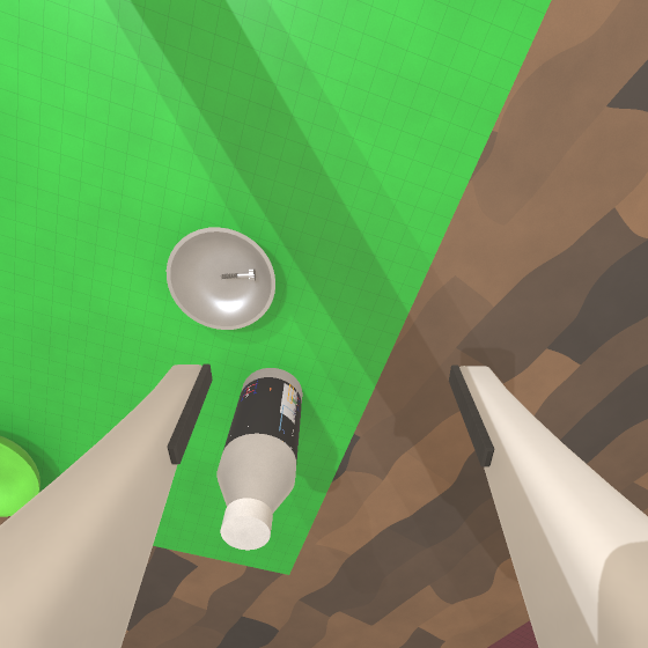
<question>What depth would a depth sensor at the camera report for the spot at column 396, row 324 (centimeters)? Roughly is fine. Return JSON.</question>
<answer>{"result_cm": 36}</answer>
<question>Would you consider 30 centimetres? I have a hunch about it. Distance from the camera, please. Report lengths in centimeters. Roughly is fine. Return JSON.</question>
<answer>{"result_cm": 36}</answer>
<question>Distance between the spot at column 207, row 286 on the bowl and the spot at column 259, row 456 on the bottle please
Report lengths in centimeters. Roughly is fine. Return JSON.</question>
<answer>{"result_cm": 14}</answer>
